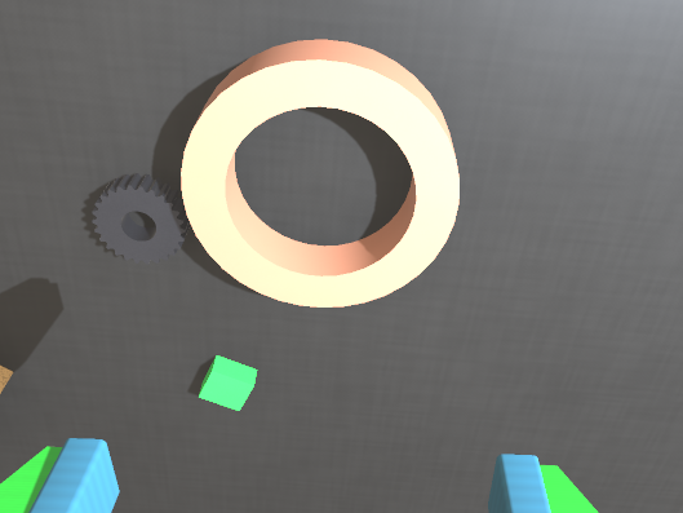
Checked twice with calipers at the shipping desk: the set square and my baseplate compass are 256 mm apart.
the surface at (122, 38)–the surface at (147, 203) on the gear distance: 66 mm.
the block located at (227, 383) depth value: 347 mm.
